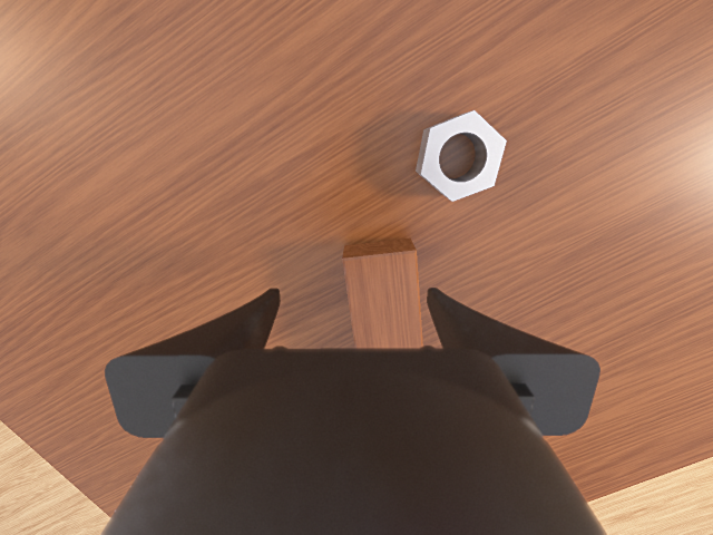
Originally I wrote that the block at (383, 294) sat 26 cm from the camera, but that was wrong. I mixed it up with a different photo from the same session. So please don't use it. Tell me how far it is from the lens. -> 19.8 cm
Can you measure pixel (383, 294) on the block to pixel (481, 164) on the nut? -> 8.6 cm
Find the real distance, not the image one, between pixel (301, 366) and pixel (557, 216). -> 19.7 cm
